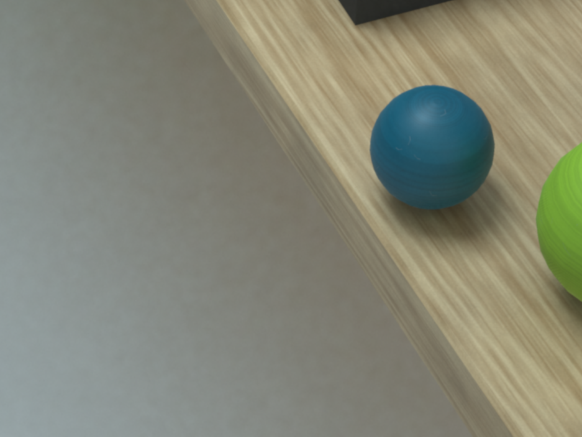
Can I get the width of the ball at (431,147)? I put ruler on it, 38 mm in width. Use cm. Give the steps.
Actual size = 3.8 cm (your figure)
No estimate is needed, so the answer is 3.8 cm.
